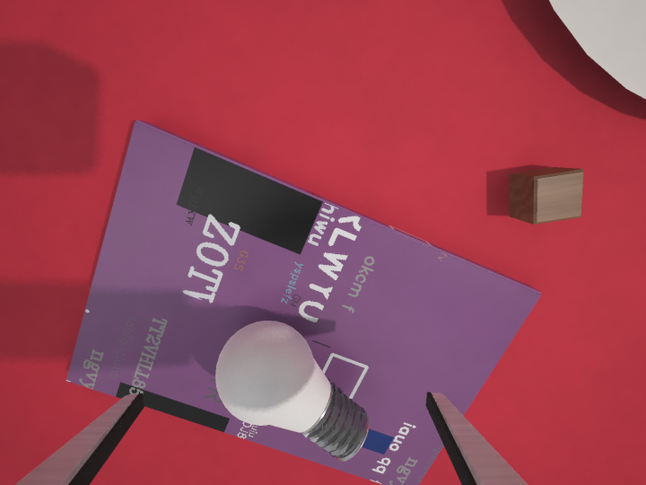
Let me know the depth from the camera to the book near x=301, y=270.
Approx. 0.162 meters.
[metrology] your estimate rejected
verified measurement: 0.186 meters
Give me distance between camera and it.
0.186 meters.
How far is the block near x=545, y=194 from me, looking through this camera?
Approx. 0.163 meters.
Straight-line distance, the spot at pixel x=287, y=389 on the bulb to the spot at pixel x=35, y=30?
Approx. 0.214 meters.
